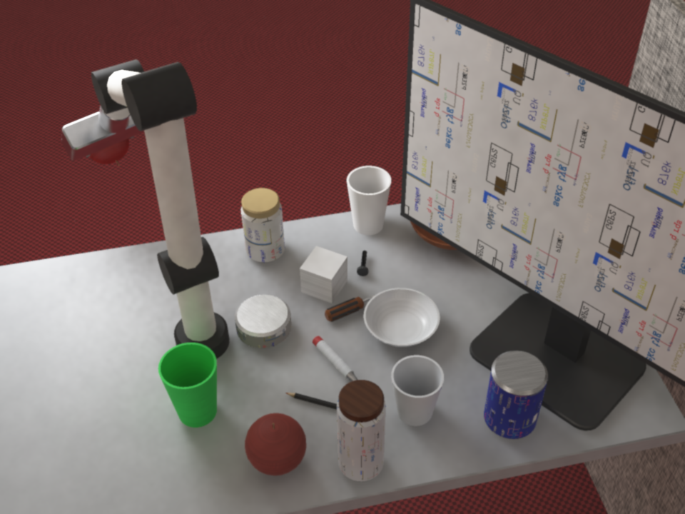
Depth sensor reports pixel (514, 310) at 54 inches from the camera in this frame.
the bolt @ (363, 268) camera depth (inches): 56.2
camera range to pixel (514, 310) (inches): 54
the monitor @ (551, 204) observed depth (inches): 45.1
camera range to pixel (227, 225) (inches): 99.6
